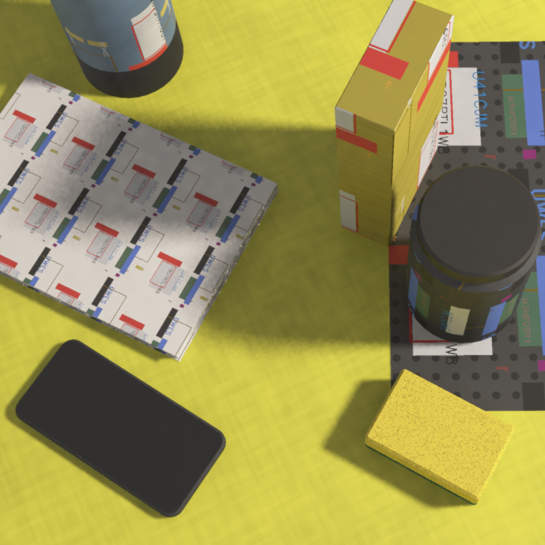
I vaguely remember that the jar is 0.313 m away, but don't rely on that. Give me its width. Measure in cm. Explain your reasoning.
Distance ~ 69.5 cm
Opposite edges: (410, 230), (529, 276)
Apparent span = sqrt((529 - 410)**2 + (276 - 230)**2) = 128 px
Focal length ~ 1050 px
True span = distance * apparent span / focal length = 69.5 * 128 / 1050 = 8.5 cm
